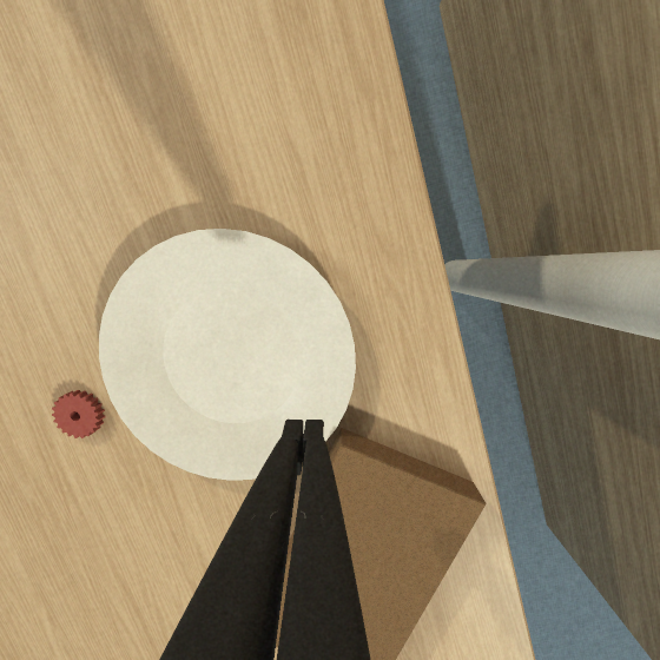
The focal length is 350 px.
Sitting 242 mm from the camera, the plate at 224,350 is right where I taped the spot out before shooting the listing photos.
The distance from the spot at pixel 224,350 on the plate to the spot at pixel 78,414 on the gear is 126 mm.
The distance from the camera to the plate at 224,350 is 242 mm.
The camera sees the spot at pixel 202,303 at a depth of 237 mm.
